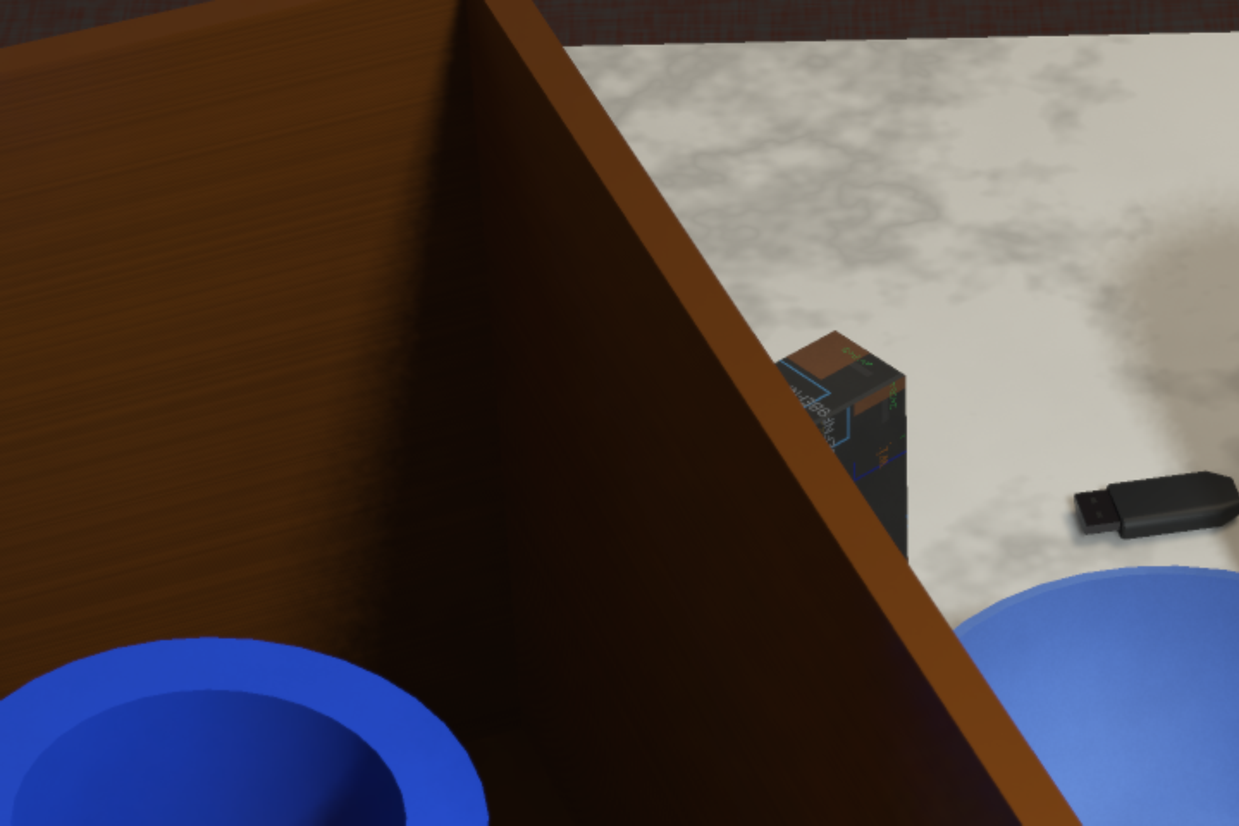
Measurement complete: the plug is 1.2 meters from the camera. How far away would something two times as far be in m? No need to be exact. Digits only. 2.4
